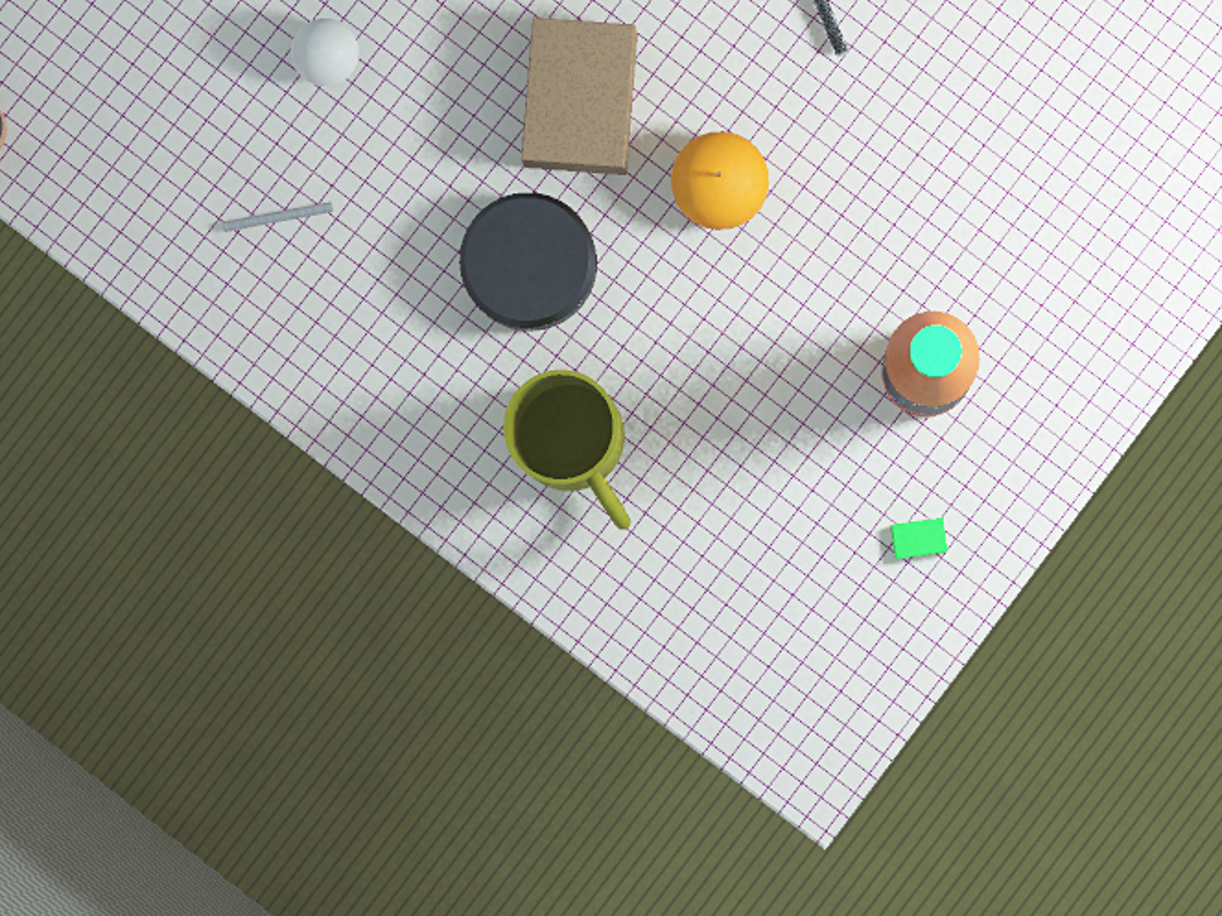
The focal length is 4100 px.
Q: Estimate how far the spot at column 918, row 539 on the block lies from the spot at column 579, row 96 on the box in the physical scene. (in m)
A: 0.35
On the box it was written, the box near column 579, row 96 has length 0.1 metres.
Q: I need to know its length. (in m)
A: 0.1
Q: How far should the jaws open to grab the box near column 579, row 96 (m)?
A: 0.07
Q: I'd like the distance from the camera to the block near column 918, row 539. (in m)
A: 2.73
